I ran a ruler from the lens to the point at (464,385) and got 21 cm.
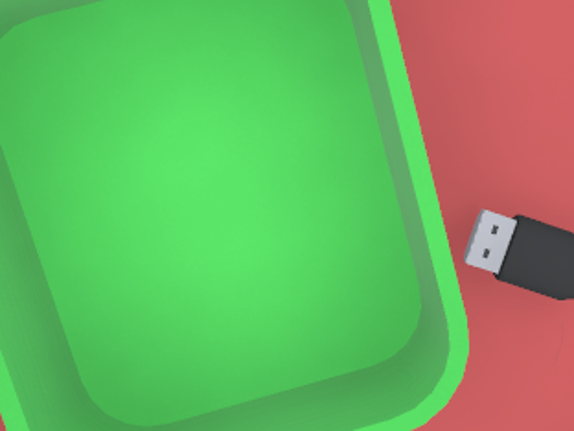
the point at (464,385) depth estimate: 21 cm
